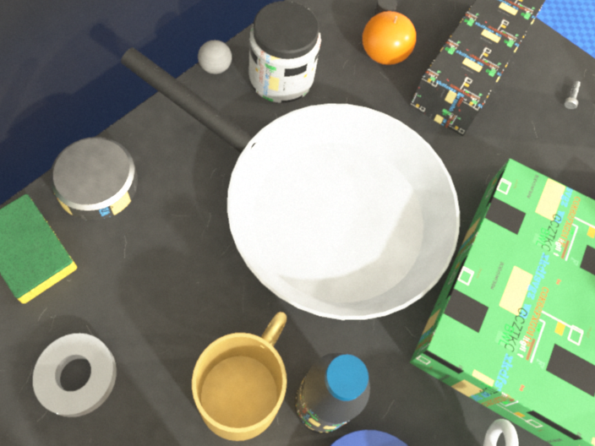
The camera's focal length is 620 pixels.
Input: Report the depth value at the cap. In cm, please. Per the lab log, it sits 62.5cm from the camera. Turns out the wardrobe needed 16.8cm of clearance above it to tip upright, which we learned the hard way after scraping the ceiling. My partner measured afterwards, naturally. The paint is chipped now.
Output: 62.5 cm
